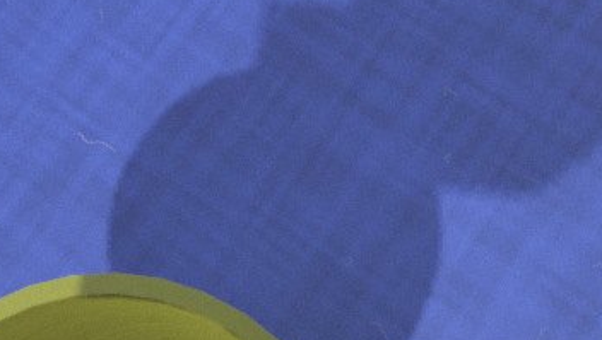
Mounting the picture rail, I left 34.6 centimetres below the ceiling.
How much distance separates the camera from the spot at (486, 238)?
approximately 20.1 centimetres
